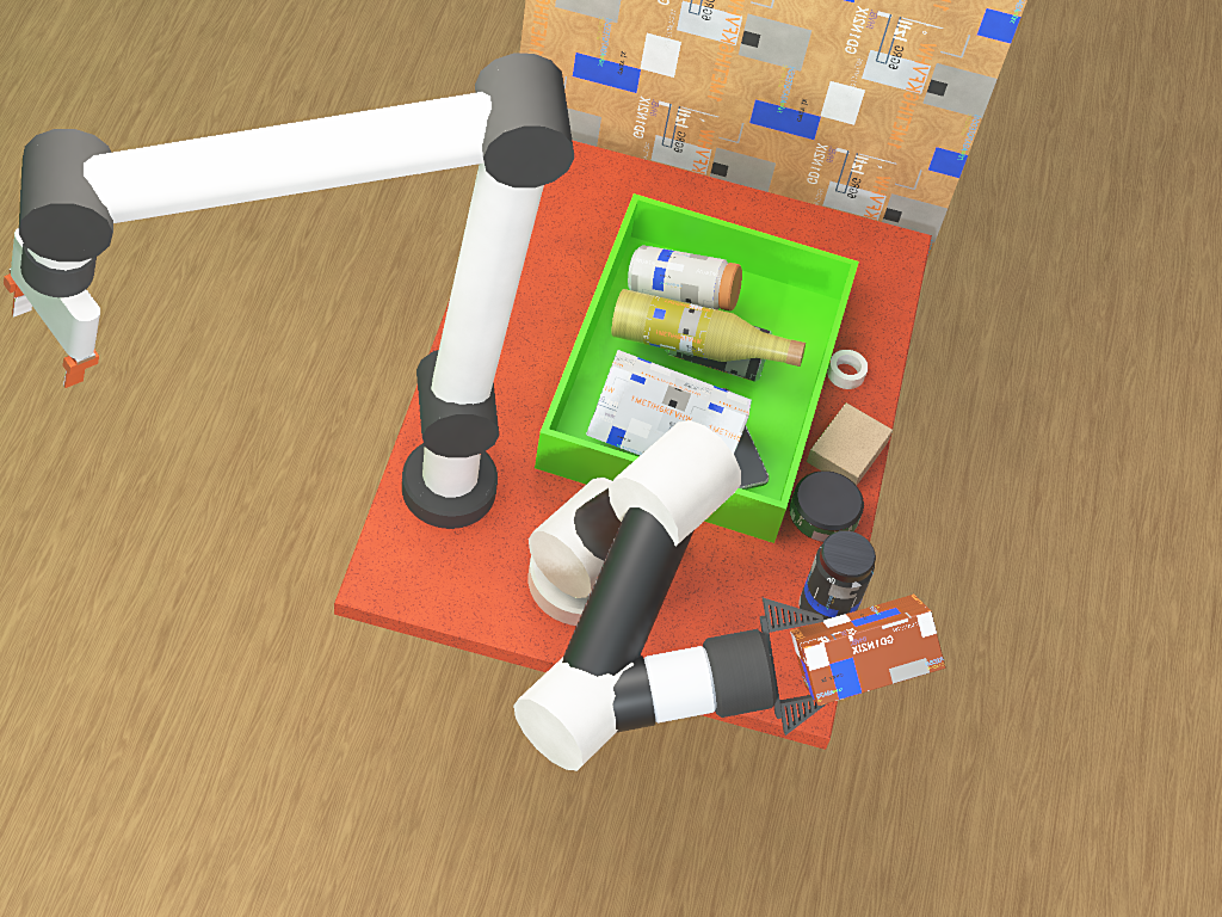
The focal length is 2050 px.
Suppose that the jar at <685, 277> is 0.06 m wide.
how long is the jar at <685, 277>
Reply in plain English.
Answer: The overall length of the jar at <685, 277> works out to 0.14 m.
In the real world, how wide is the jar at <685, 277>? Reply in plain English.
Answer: For the jar at <685, 277>, the width is 0.06 m.
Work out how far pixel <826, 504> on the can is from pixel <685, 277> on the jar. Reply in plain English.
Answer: A straight line from pixel <826, 504> on the can to pixel <685, 277> on the jar would be 0.34 m long.
